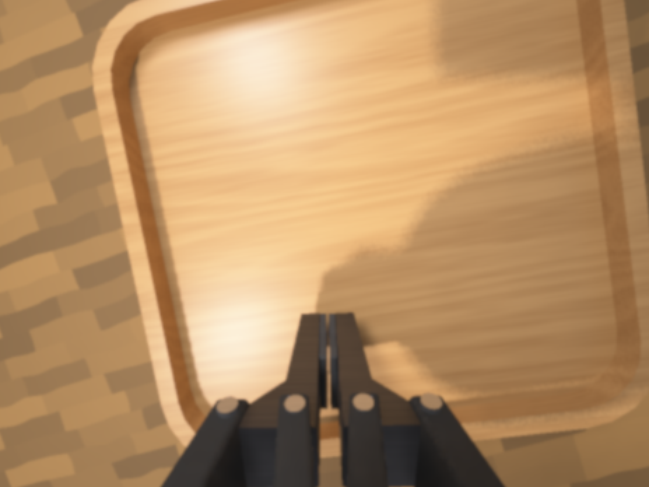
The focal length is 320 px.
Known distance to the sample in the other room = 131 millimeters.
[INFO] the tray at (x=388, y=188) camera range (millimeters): 118
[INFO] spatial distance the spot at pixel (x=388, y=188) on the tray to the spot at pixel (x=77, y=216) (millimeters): 125
